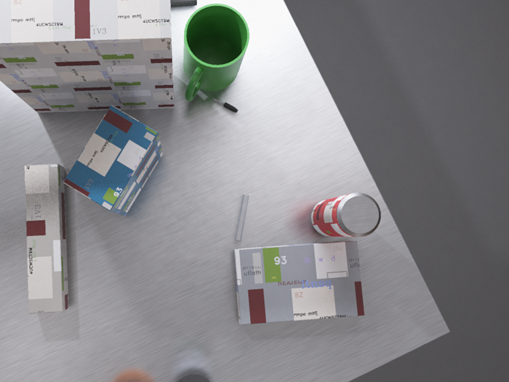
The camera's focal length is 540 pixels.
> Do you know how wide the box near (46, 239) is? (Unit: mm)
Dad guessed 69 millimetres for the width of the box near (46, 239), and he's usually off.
It measures about 52 millimetres.
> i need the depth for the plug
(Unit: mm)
Around 781 millimetres.
